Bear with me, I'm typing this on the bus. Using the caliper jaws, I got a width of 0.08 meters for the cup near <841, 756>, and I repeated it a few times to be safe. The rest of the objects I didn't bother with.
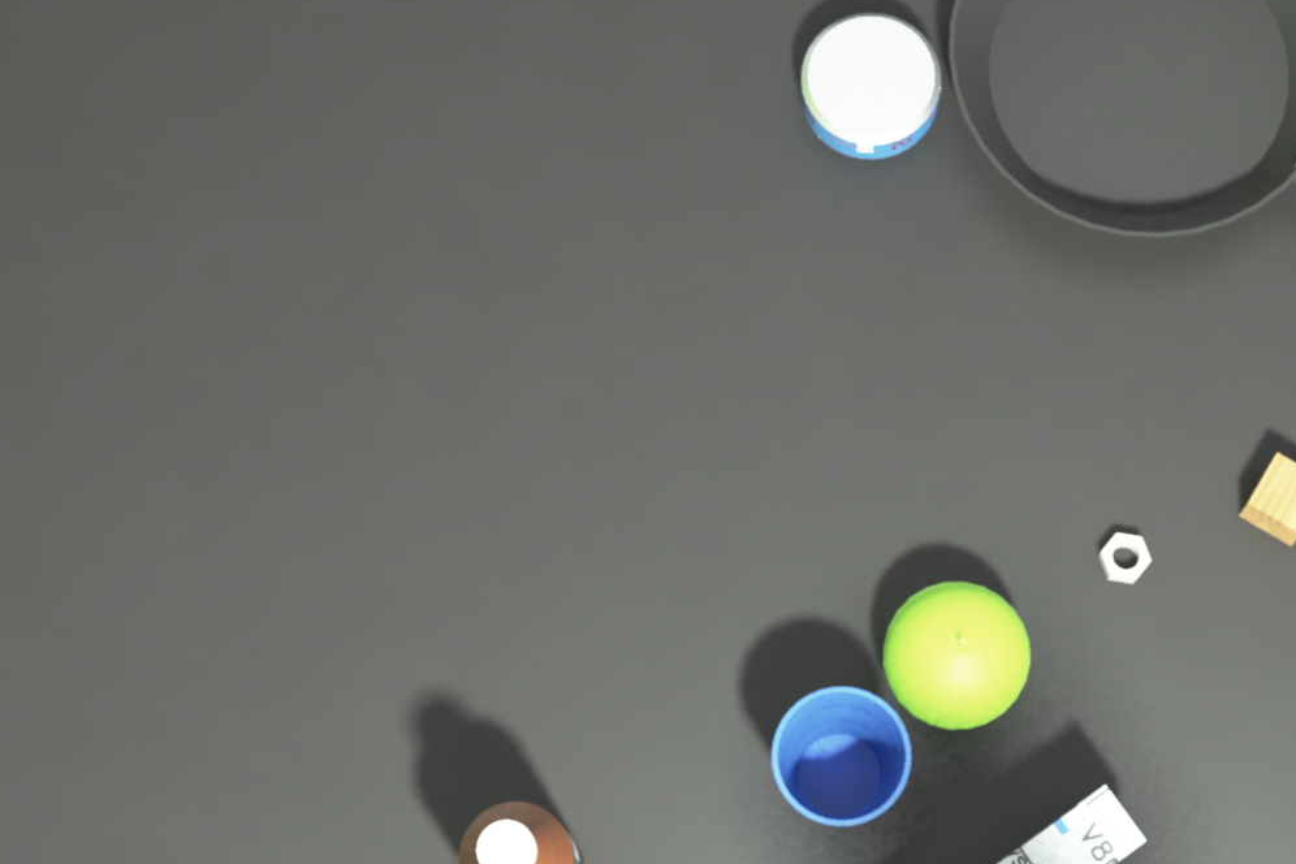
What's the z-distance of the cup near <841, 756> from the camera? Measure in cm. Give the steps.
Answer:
Actual span = 8.0 cm (from the question)
Endpoints: (772, 756), (910, 756)
Span in pixels = 910 − 772 = 138 px
Focal length ≈ 2820 px
Depth = focal length × actual span ÷ span in pixels = 2820 × 8.0 ÷ 138 = 163.5 cm
